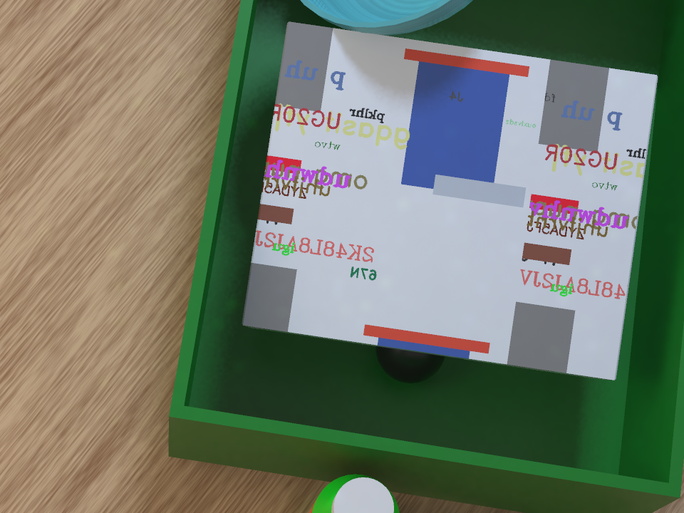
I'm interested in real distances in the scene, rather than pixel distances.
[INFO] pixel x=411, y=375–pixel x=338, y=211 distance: 11.4 cm
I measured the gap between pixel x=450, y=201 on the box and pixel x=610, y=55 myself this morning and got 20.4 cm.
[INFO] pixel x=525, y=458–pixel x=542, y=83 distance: 21.6 cm
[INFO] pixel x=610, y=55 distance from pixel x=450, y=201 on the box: 20.4 cm
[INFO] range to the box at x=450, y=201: 94.4 cm
